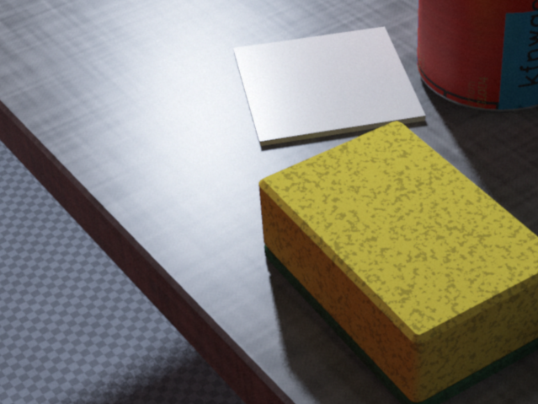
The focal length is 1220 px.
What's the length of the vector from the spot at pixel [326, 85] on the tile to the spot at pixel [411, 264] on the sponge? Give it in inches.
My estimate is 7 inches.
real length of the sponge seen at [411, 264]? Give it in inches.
Probably 4 inches.
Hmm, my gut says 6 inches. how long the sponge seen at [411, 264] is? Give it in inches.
Approximately 4 inches.
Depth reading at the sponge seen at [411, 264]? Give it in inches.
That's 16 inches.
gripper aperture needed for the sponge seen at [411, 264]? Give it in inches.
3 inches wide.
